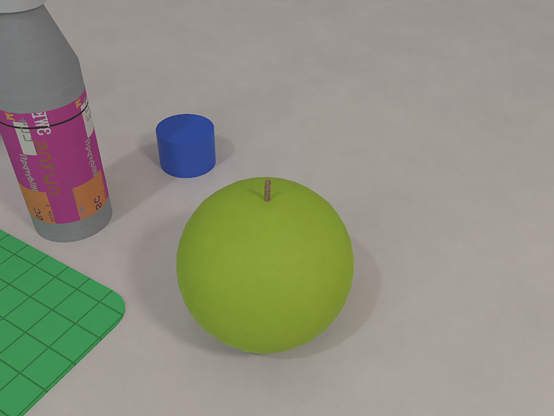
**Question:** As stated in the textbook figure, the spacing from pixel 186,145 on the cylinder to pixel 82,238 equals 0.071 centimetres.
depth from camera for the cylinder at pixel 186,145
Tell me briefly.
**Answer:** Depth: 34.5 centimetres.

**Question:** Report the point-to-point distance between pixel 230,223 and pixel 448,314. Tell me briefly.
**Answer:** Just about 13.7 centimetres.

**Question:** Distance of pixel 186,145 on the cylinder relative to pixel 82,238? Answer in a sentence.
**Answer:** 0.071 centimetres can't be right. It looks like about 8.9 centimetres.

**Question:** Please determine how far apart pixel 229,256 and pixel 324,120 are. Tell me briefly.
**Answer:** ~24.5 centimetres

